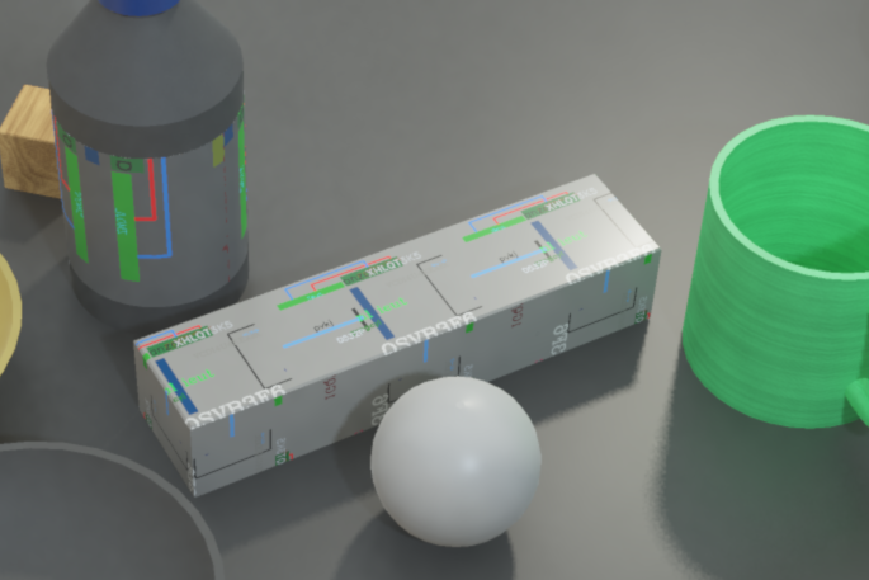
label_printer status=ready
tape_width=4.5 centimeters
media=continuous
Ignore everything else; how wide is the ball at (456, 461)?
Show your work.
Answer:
Depth ~ 71.6 cm
Edge pixels: (371, 455), (540, 467)
Size in the image = sqrt((540 - 371)**2 + (467 - 455)**2) = 169 px
Focal length ~ 2190 px
Physical size = depth * size in the image / focal length = 71.6 * 169 / 2190 = 5.5 cm
